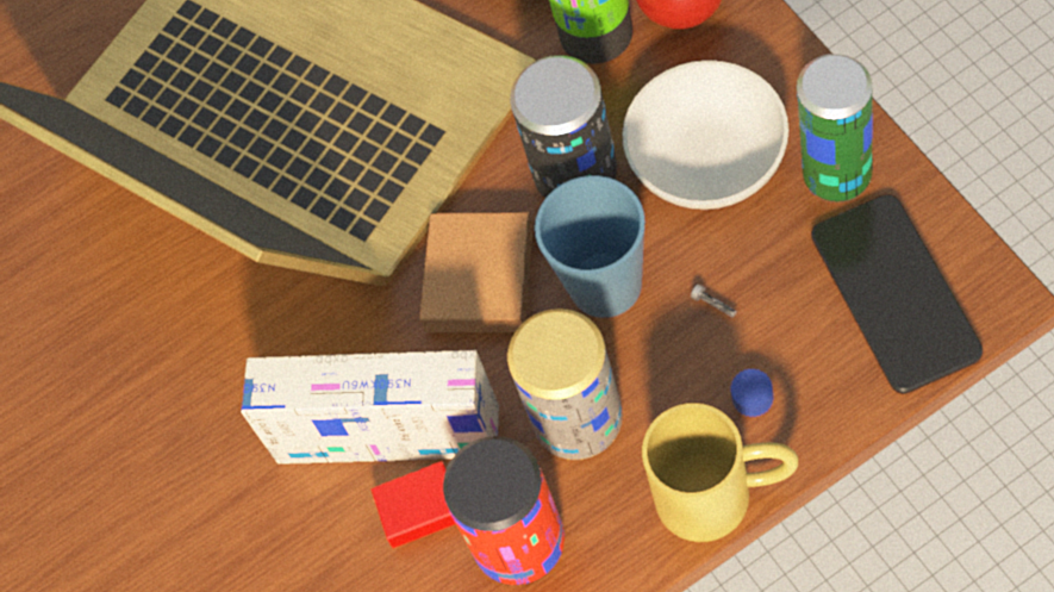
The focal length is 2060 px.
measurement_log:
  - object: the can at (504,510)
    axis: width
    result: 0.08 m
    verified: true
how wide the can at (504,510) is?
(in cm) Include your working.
Real size ≈ 8.0 cm (as stated)
Answer: 8.0 cm
